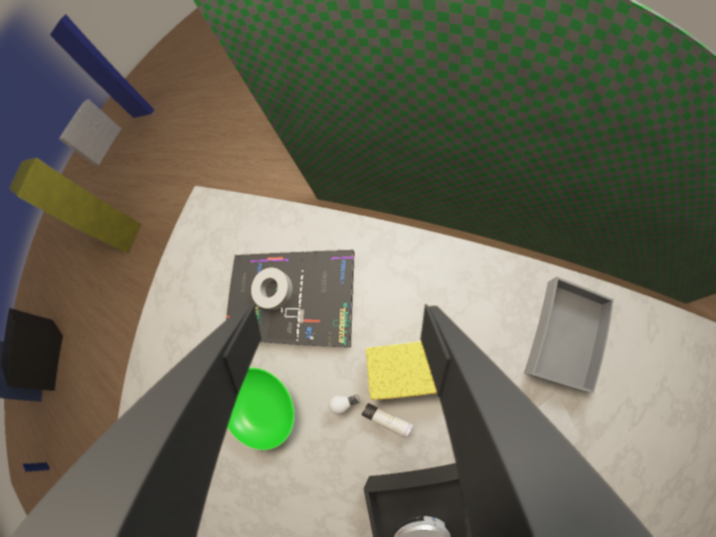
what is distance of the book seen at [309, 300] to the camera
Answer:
Approximately 43.1 centimeters
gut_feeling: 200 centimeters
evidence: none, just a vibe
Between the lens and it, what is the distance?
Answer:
Approximately 43.1 centimeters
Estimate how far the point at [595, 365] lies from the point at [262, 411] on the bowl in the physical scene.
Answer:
Approximately 50.9 centimeters
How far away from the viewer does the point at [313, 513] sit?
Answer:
Approximately 34 centimeters
